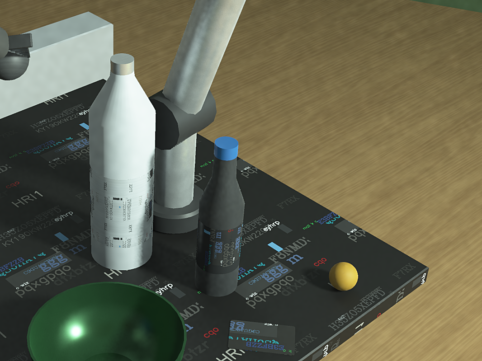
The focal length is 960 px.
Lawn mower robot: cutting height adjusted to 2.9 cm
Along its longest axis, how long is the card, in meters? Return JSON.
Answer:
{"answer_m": 0.09}
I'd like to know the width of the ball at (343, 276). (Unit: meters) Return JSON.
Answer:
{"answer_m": 0.04}
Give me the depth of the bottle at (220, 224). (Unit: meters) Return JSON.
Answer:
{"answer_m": 1.24}
